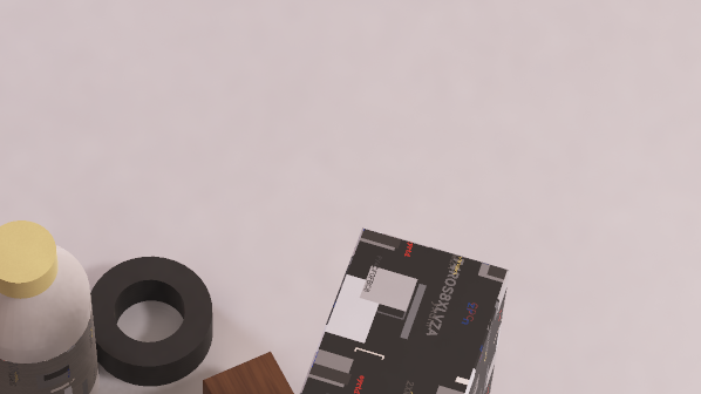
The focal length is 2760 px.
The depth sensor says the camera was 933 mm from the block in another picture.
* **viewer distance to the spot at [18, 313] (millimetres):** 1142
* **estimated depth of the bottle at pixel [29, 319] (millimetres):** 1144
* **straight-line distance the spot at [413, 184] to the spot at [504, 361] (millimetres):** 101
